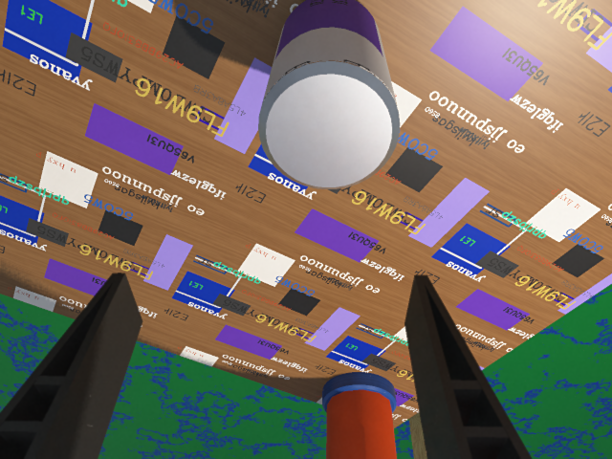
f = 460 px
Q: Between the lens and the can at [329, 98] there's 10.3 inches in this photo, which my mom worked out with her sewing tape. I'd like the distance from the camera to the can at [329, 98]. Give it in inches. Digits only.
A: 10.3
